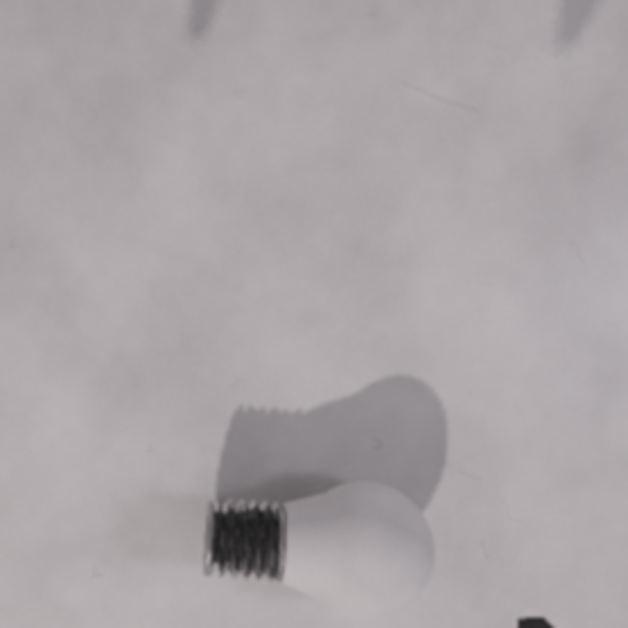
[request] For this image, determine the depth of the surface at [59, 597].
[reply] about 268 mm
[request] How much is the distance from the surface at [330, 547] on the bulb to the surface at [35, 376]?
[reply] about 120 mm
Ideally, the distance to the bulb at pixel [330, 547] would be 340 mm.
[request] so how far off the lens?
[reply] about 242 mm
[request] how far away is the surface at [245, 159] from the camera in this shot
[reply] about 274 mm
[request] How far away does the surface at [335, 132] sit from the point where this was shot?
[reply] about 278 mm
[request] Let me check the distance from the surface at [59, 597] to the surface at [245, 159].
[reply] about 174 mm
